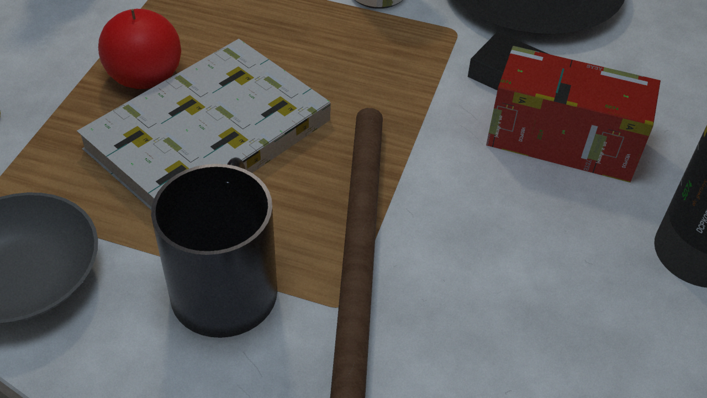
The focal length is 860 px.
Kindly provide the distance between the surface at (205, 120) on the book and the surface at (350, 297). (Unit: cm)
Approx. 23.4 cm
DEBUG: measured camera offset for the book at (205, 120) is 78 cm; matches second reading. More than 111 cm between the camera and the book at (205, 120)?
No
